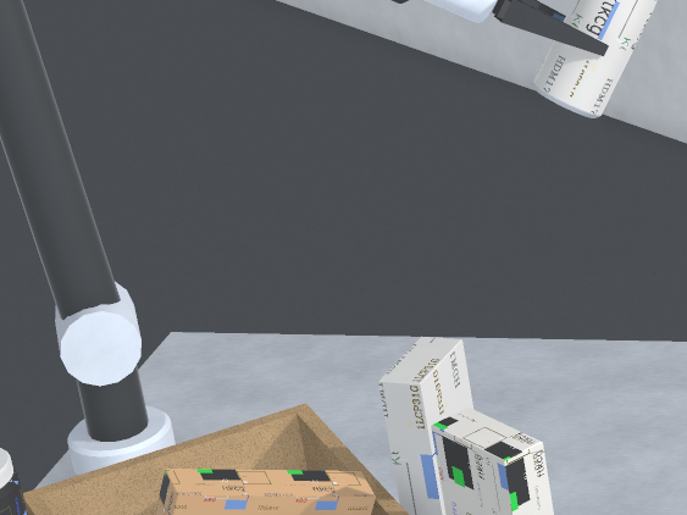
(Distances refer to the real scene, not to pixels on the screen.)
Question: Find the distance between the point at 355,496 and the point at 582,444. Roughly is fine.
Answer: 0.3 m

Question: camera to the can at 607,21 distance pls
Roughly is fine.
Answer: 2.8 m

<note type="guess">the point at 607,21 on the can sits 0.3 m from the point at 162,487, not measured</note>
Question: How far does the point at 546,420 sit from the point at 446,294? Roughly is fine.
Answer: 2.5 m

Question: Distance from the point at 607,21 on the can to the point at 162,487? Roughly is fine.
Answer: 0.6 m

